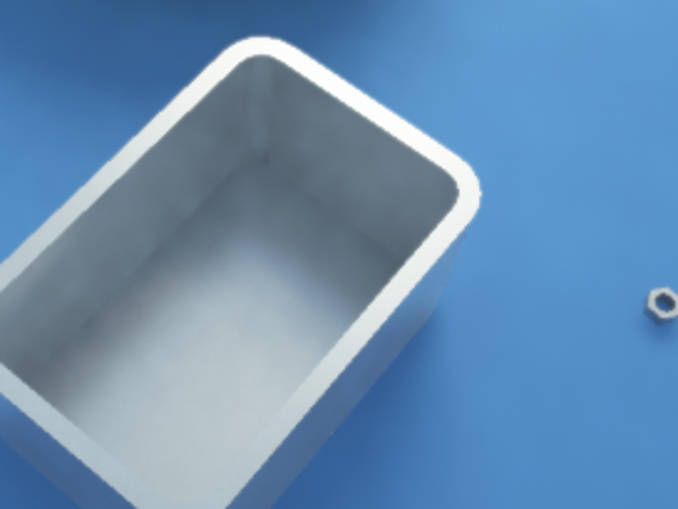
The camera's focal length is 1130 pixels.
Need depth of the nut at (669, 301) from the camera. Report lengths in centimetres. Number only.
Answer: 36.1
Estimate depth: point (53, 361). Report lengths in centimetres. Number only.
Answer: 32.8
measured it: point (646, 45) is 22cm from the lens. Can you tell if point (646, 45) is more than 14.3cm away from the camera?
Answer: yes
